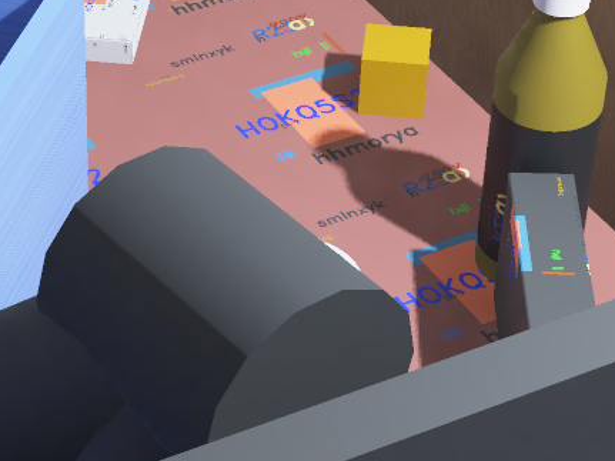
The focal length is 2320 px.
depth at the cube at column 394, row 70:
57 inches
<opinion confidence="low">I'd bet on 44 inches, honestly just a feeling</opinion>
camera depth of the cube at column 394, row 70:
57 inches
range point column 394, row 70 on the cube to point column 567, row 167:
8 inches
